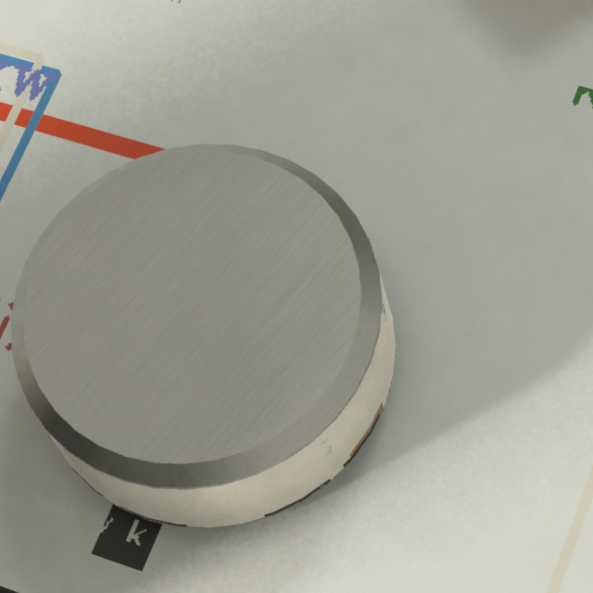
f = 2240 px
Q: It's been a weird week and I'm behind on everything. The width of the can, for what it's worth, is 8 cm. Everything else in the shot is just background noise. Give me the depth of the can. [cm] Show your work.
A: Physical span = 8.0 cm (from the question)
Edge pixels: (54, 440), (362, 228)
Span in the image = sqrt((362 - 54)^2 + (440 - 228)^2) = 374 px
Depth = focal length * physical span / span in the image = 2240 * 8.0 / 374 = 47.9 cm
